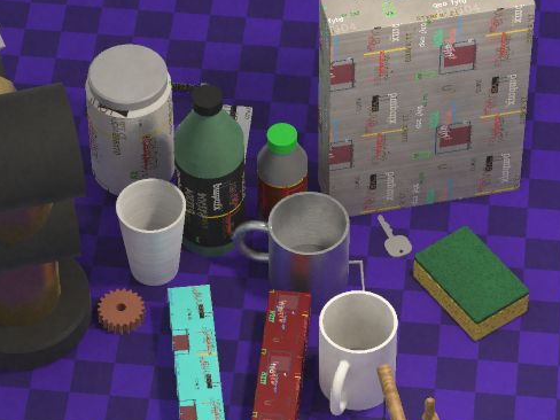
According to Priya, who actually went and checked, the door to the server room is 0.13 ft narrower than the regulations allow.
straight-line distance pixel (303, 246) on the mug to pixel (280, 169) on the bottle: 0.3 ft
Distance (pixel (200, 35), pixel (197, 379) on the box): 1.6 ft
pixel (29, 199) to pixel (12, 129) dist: 0.2 ft
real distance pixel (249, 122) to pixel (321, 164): 0.4 ft
